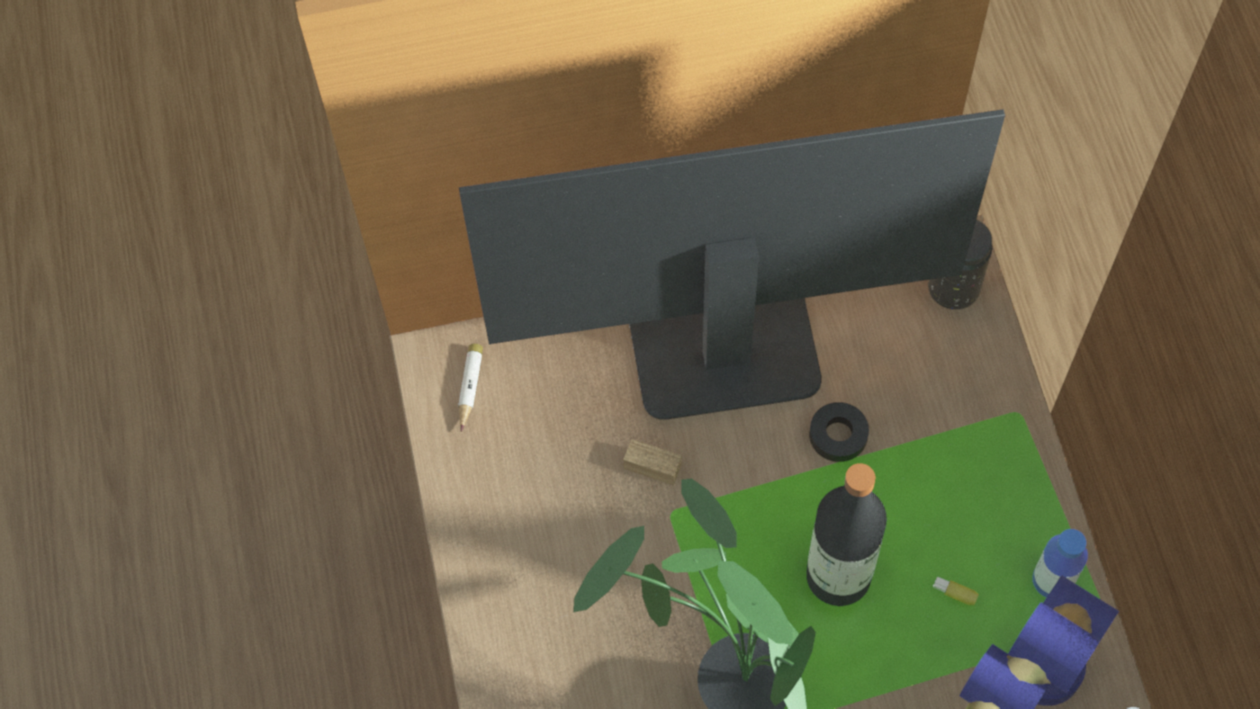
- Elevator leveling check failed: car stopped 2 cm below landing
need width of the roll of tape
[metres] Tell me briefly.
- 0.07 metres or so.
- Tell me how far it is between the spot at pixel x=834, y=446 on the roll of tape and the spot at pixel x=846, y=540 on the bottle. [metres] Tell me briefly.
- Roughly 0.26 metres in a straight line.
